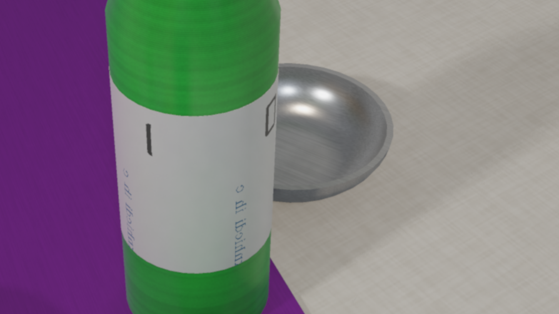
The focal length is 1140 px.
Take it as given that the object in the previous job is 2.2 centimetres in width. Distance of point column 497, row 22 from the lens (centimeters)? 64.8 cm.
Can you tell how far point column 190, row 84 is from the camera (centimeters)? 37.2 cm.
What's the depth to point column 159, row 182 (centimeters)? 40.2 cm.
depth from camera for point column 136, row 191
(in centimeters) 41.2 cm.
